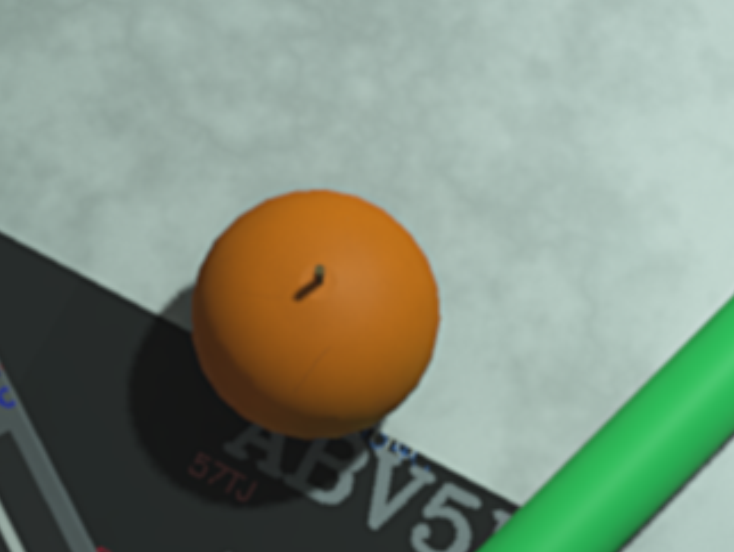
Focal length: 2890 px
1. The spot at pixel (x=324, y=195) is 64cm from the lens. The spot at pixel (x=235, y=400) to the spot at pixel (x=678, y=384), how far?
10cm.
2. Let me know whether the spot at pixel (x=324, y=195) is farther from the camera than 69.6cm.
No.
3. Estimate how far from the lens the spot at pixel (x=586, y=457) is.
64.8cm.
